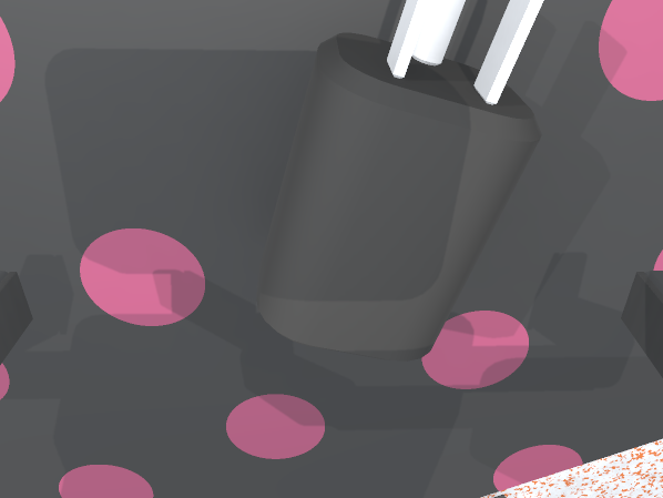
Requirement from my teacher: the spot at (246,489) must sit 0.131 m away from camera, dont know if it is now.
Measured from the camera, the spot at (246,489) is 0.153 m away.
